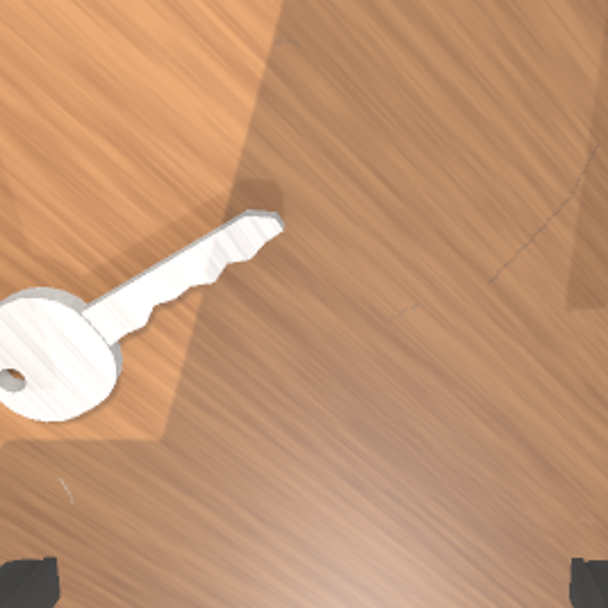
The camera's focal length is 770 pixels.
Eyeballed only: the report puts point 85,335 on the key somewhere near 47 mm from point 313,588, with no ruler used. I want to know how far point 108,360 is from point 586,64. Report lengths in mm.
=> 75
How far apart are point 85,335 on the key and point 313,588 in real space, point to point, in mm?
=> 60
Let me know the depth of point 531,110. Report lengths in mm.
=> 96
